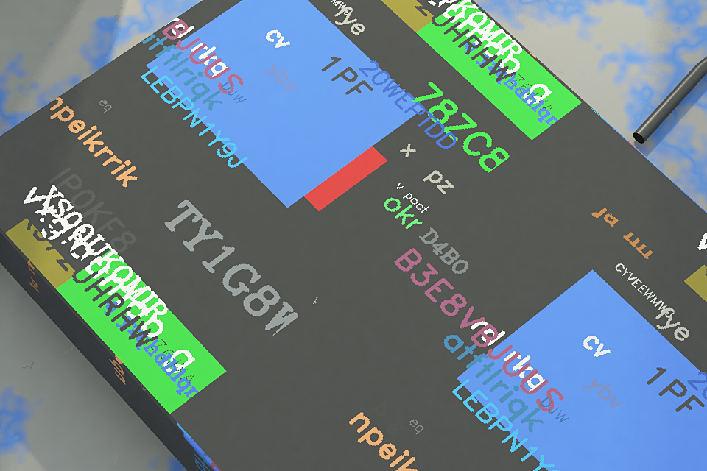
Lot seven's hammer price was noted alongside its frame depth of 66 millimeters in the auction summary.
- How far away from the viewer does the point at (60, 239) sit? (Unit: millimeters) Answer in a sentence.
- Measured from the camera, the point at (60, 239) is 608 millimeters away.
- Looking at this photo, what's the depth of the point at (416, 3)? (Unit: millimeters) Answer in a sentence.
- Relative to the camera, the point at (416, 3) sits at a depth of 655 millimeters.
